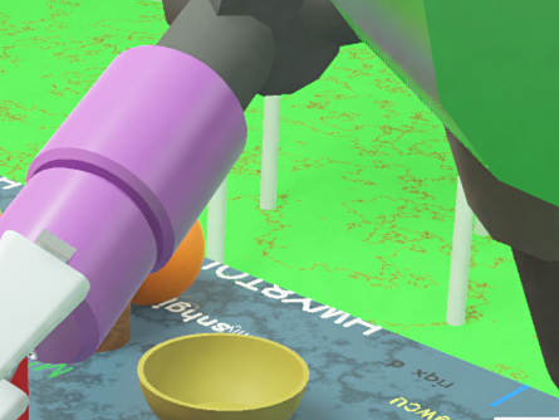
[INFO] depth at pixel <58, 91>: 364 centimetres
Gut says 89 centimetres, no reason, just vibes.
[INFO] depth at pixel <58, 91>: 364 centimetres
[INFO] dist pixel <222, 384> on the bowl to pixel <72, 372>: 9 centimetres
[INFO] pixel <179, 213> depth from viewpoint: 65 centimetres
